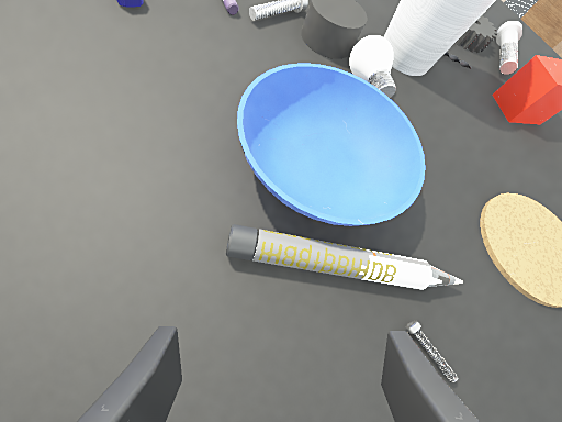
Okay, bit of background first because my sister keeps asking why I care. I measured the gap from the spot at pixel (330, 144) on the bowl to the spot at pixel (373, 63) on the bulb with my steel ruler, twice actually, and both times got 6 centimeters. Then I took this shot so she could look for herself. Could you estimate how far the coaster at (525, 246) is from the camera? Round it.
Depth: 16 centimeters.
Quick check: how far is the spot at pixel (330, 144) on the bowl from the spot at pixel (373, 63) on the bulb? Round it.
That's given as 6 centimeters.
